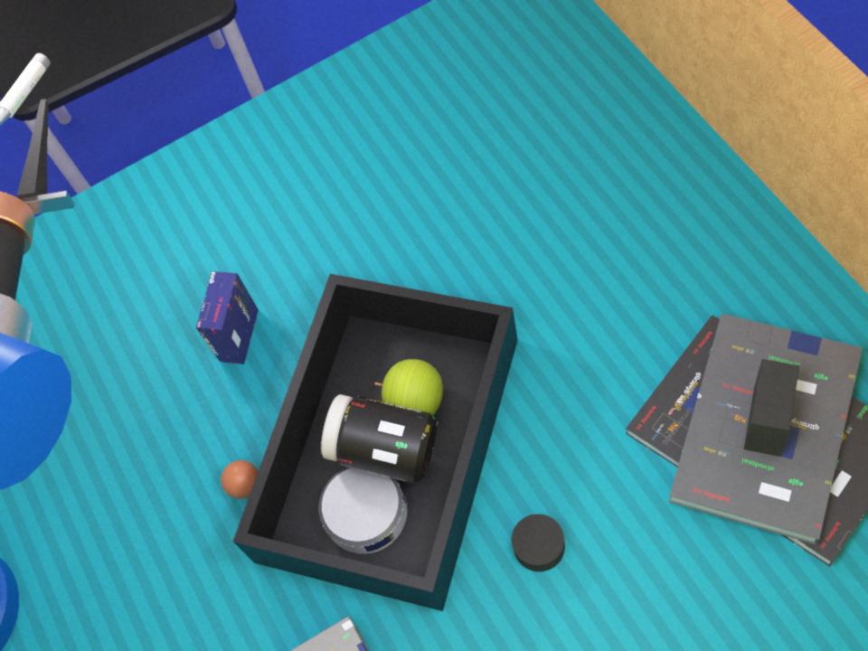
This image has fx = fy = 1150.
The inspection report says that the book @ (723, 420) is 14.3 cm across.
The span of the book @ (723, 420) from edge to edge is 14.3 cm.
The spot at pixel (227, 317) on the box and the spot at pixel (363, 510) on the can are 25.8 cm apart.
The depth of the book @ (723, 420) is 115.7 cm.
